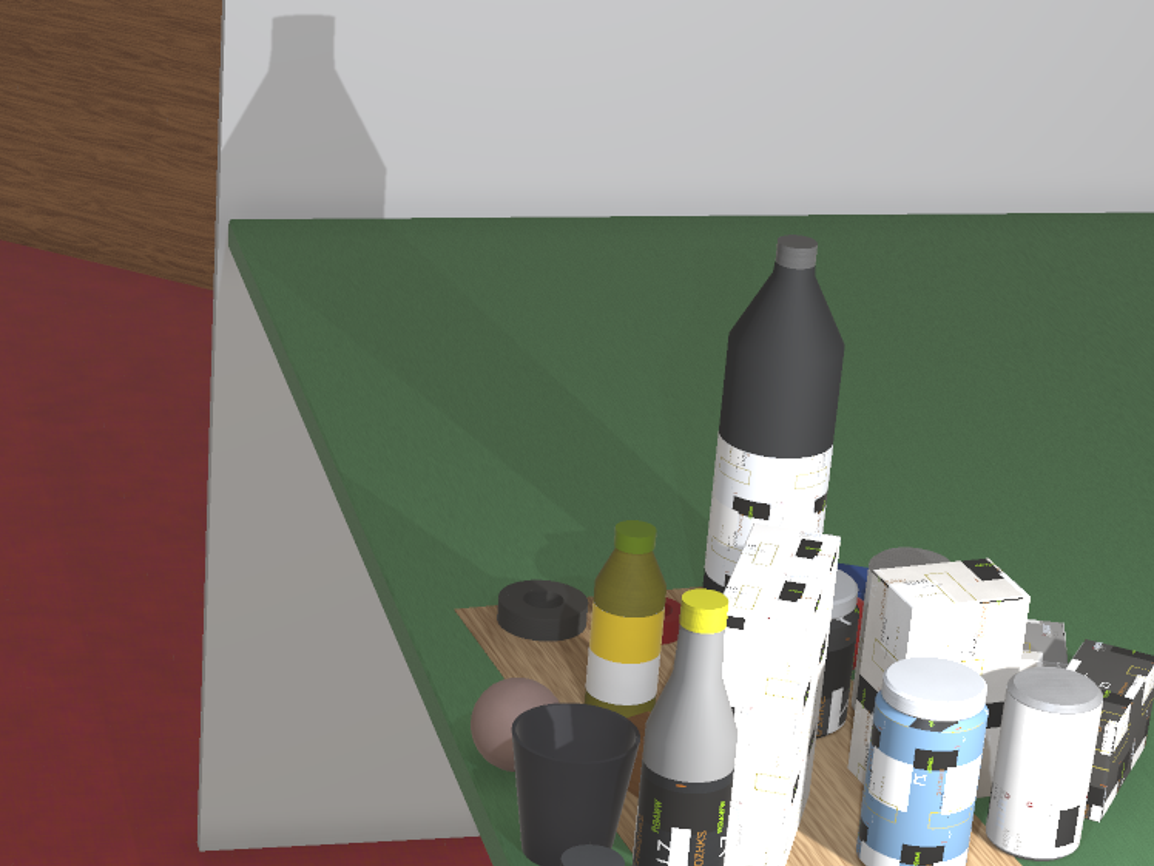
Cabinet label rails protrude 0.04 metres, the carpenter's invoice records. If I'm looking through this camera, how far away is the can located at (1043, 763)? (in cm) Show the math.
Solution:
Actual span ≈ 13.3 cm
Edge pixels: (1027, 858), (1059, 668)
Span in the image = √((1059 − 1027)² + (858 − 668)²) = 193 px
Focal length ≈ 3440 px
Distance = focal length × actual span ÷ span in the image = 3440 × 13.3 ÷ 193 = 237.1 cm
